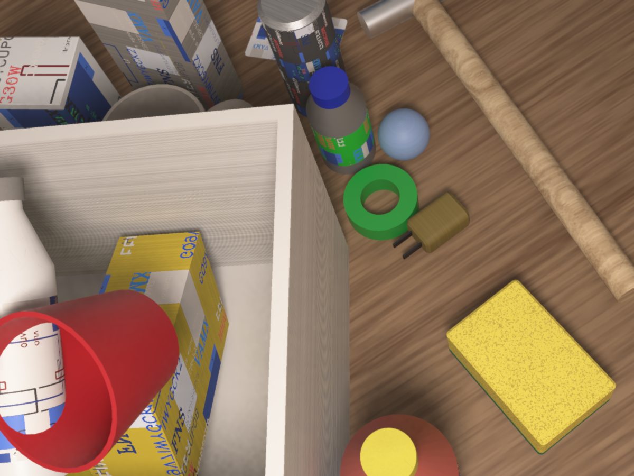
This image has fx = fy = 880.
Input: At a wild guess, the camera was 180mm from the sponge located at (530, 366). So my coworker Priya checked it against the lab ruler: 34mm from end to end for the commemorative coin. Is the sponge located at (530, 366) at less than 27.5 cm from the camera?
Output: No.
